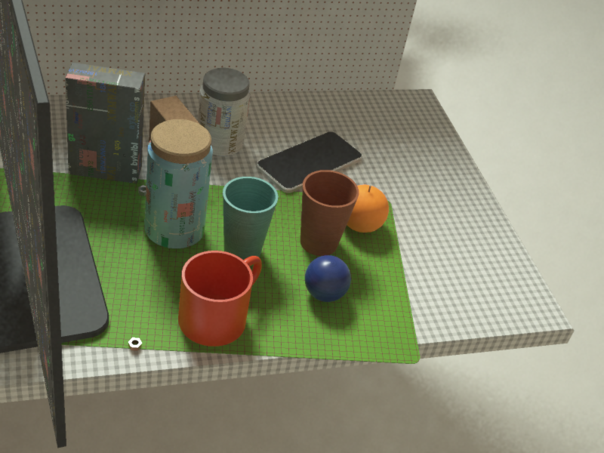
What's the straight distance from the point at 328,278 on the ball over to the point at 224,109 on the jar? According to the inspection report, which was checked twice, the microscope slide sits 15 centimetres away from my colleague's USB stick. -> Roughly 30.5 centimetres.
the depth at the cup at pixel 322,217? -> Roughly 110.7 centimetres.
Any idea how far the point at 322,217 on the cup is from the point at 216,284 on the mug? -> Roughly 15.6 centimetres.
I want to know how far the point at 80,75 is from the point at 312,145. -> Roughly 36.5 centimetres.
